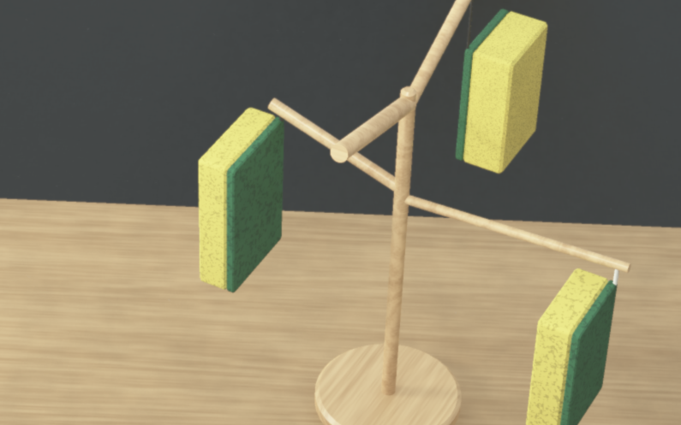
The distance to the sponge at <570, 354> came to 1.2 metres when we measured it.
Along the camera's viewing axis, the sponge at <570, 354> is 1.2 metres out.
